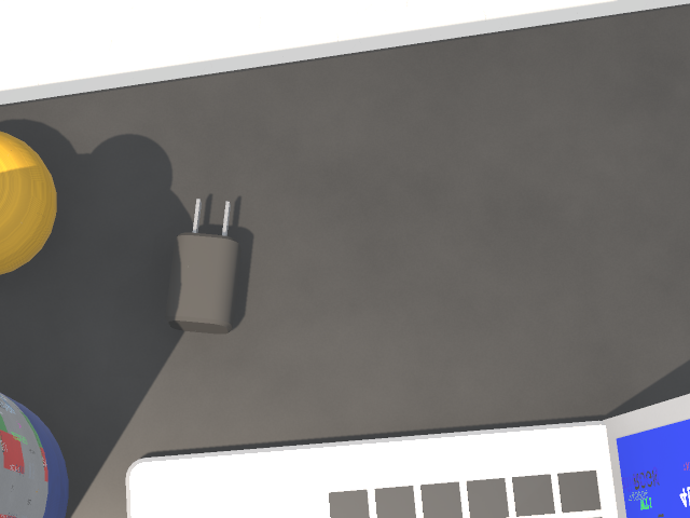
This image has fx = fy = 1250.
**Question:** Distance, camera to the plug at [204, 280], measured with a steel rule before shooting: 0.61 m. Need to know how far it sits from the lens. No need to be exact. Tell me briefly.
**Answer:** From what you told me, 0.61 m.

